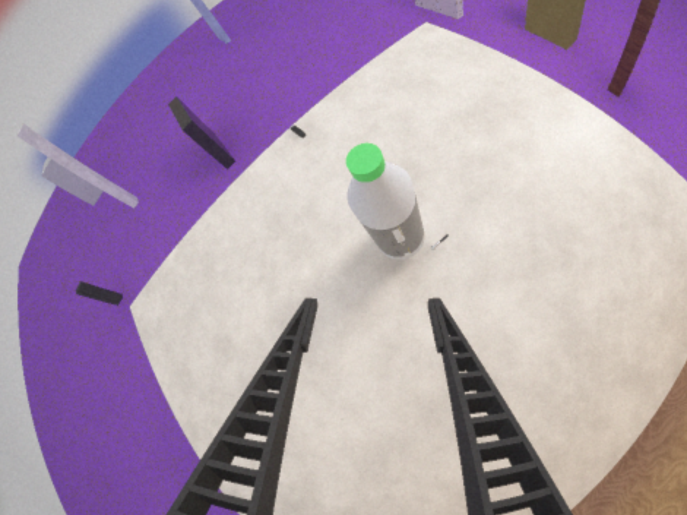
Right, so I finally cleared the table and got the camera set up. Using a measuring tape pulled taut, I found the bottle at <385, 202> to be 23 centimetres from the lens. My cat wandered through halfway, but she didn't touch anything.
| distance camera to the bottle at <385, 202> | 23 centimetres |
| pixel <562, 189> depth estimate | 30.2 centimetres |
